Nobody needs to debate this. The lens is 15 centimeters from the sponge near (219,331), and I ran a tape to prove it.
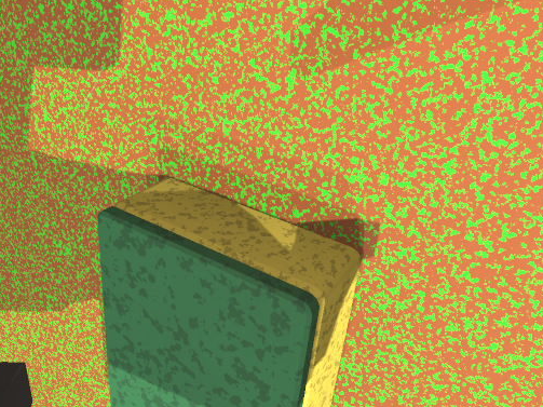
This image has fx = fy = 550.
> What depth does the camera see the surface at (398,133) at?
around 13.7 centimeters
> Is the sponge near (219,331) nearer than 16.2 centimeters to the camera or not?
yes
